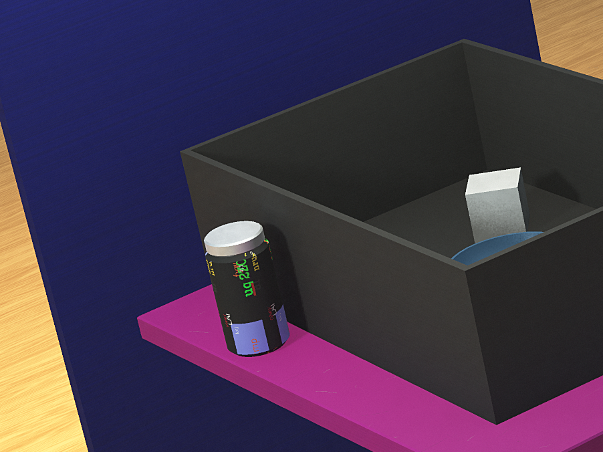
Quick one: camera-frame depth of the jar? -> It's about 3.07 m away.
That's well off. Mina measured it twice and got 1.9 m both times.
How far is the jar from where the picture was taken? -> The stated value is 1.9 m.
